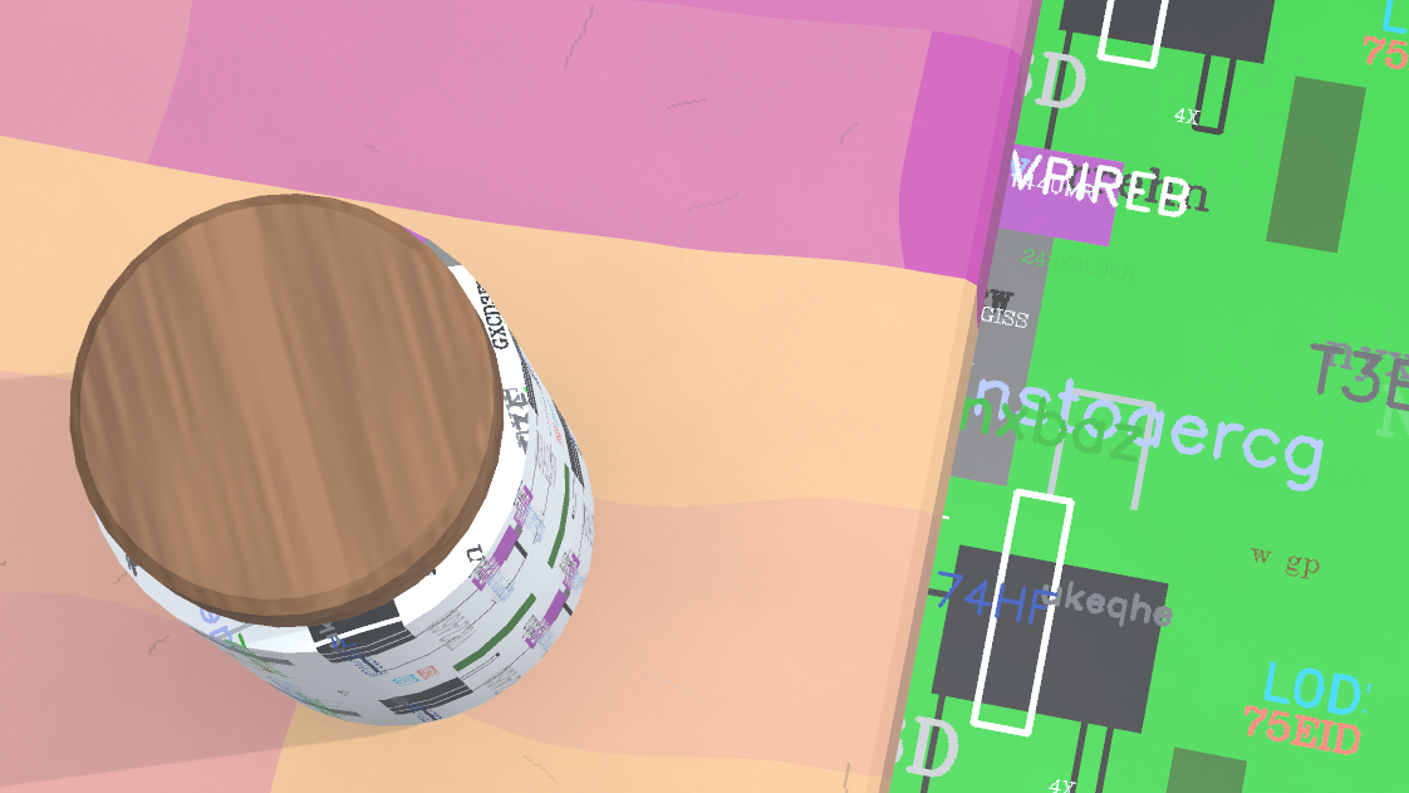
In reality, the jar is 64 mm wide.
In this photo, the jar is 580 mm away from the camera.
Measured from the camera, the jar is 580 mm away.
